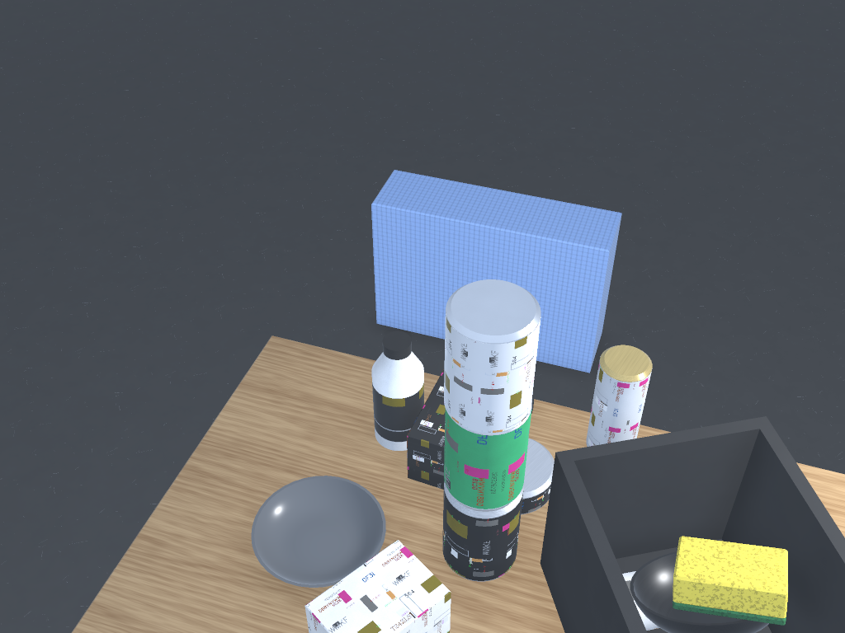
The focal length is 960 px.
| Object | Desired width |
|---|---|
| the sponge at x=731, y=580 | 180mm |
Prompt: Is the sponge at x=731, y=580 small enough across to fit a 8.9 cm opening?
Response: Yep

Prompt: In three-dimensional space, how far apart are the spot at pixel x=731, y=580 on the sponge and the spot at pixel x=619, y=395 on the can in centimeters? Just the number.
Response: 26

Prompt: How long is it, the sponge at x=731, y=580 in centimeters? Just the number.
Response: 8.5

